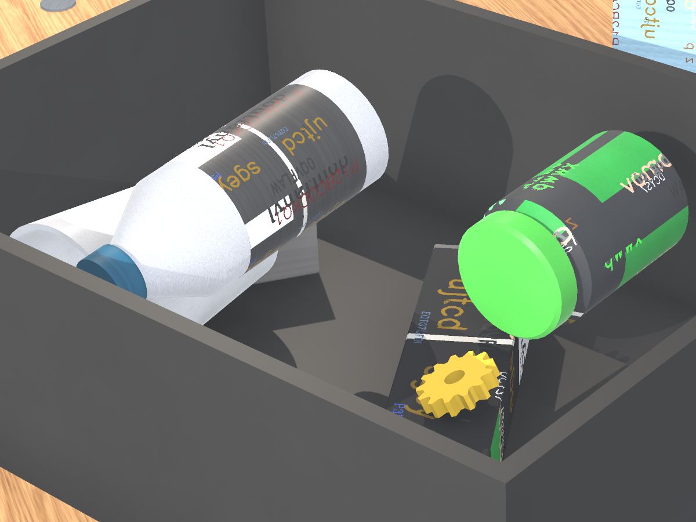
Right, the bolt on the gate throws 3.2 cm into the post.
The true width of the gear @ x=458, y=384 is 3.5 cm.
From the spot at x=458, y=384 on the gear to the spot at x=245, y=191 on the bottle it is 12.3 cm.
